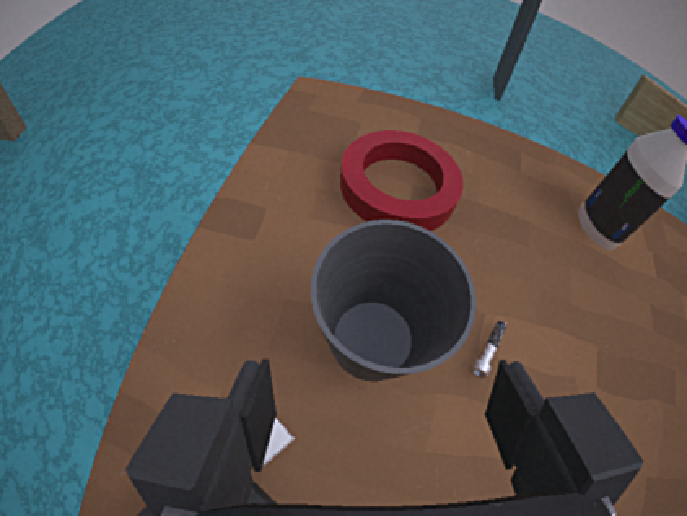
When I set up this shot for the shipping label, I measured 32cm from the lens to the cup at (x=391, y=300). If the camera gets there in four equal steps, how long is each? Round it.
8cm
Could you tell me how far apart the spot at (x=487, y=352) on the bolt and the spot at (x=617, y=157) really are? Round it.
approximately 265cm
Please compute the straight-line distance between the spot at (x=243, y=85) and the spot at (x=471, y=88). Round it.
approximately 145cm
